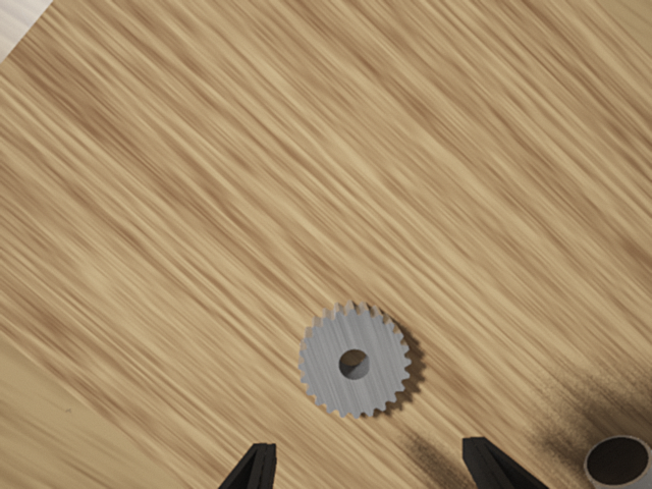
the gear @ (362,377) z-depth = 176mm
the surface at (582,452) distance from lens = 196mm
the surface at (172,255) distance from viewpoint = 185mm
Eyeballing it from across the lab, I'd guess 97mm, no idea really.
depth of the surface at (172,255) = 185mm
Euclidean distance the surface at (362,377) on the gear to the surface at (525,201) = 95mm
